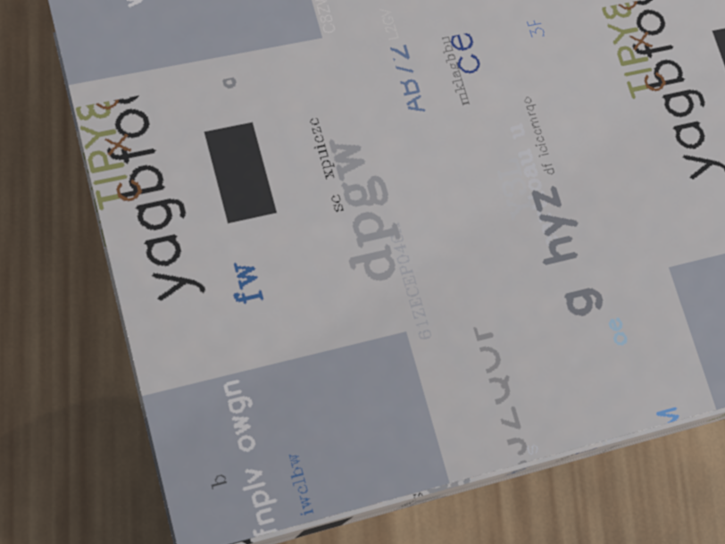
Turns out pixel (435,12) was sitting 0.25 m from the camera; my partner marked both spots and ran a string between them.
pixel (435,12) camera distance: 0.25 m.
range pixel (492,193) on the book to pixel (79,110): 0.07 m.
